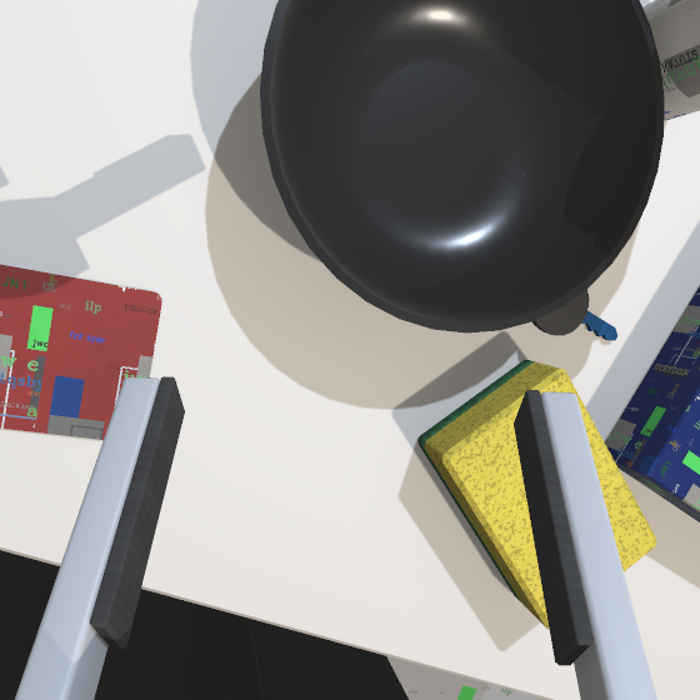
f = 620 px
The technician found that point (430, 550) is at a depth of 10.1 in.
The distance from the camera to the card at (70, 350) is 8.3 in.
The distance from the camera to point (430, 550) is 10.1 in.
